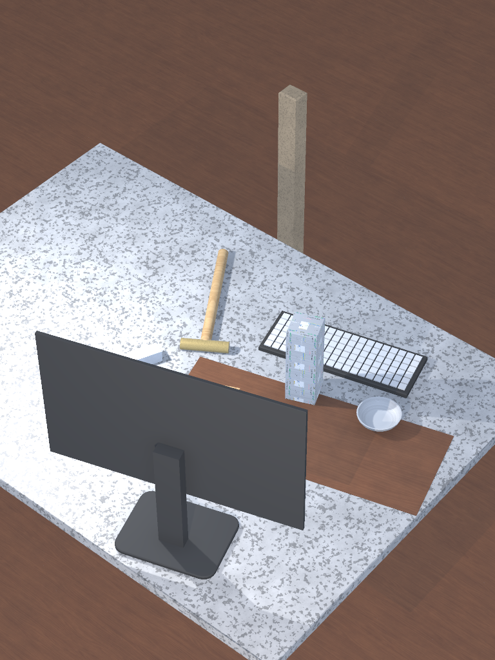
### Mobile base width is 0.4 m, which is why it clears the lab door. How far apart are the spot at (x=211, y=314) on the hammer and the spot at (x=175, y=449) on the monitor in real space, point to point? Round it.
The 3D distance between the spot at (x=211, y=314) on the hammer and the spot at (x=175, y=449) on the monitor comes to 0.7 m.

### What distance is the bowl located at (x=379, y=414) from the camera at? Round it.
Seen from the camera, the bowl located at (x=379, y=414) lies at a depth of 3.7 m.

